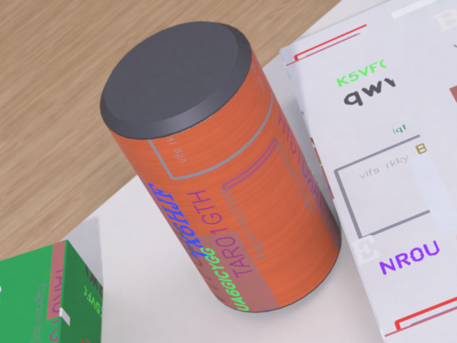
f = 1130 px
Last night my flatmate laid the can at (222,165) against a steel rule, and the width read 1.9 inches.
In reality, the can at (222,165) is 1.9 inches wide.
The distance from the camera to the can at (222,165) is 13.1 inches.
